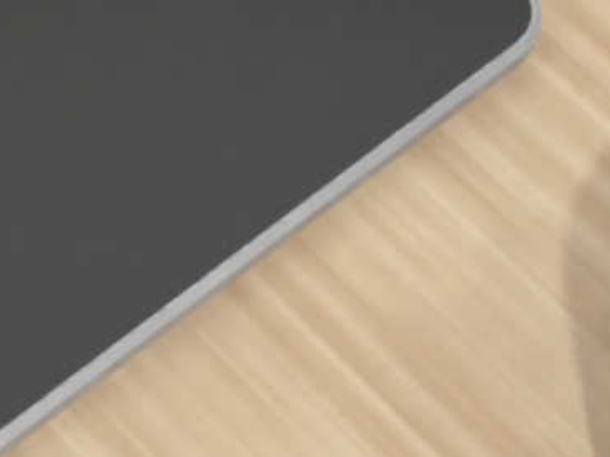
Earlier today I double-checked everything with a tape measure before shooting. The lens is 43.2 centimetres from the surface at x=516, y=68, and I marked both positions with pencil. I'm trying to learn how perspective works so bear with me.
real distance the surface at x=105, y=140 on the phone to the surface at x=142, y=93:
1.4 centimetres.
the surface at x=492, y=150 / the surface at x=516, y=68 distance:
2.2 centimetres.
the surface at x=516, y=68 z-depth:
43.2 centimetres.
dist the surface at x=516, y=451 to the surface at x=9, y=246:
12.1 centimetres.
